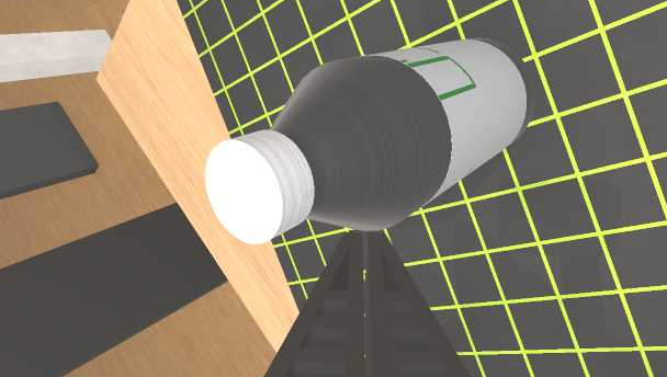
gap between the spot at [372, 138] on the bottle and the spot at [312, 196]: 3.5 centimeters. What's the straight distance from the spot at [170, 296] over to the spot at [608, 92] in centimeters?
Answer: Approximately 216.9 centimeters
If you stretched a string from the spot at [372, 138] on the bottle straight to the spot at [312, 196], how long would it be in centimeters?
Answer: 3.5 centimeters
